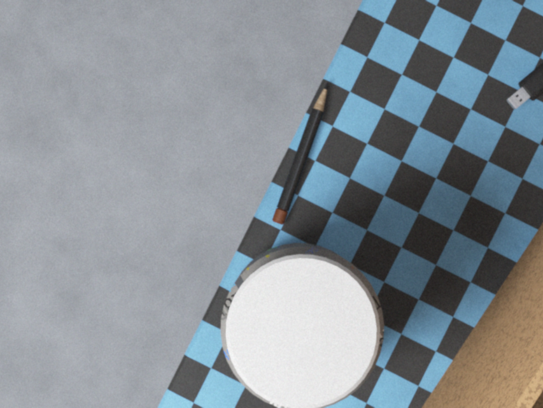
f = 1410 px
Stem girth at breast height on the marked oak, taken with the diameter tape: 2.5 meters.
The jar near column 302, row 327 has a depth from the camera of 0.74 meters.
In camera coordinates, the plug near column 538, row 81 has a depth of 0.86 meters.
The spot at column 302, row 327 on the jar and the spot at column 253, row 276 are 0.04 meters apart.
